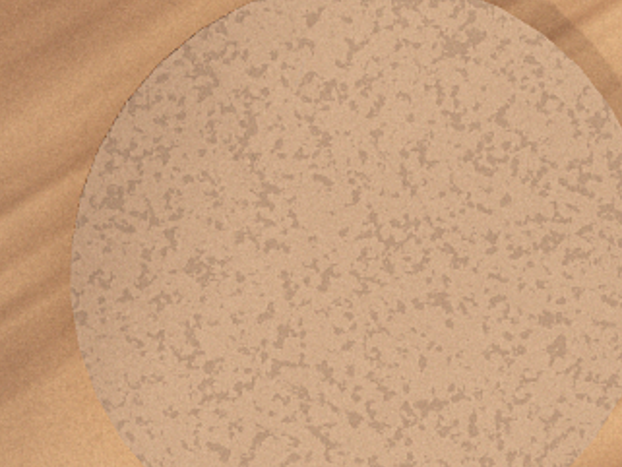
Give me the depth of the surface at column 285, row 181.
213 mm

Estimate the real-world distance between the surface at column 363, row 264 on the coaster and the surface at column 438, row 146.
22 mm

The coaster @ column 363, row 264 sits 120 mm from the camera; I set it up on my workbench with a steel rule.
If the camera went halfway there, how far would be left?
60 mm

